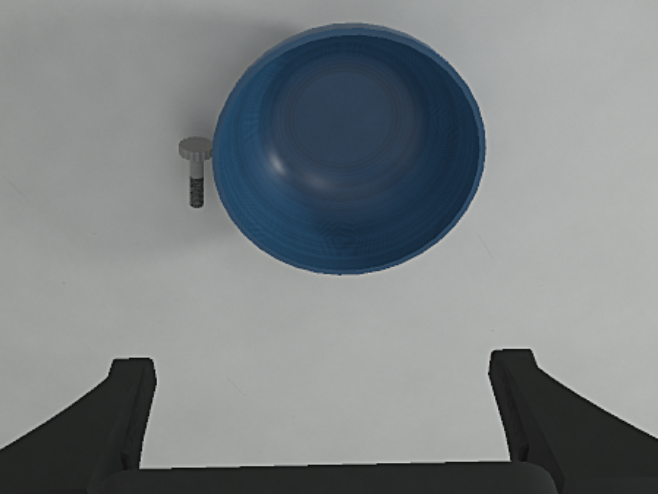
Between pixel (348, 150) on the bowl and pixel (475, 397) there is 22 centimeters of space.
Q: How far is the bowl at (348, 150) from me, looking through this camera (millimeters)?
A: 424
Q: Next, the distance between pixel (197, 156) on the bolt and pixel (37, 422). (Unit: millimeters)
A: 261
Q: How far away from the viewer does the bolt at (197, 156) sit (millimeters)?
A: 406
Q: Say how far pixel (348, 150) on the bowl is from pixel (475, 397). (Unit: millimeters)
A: 220
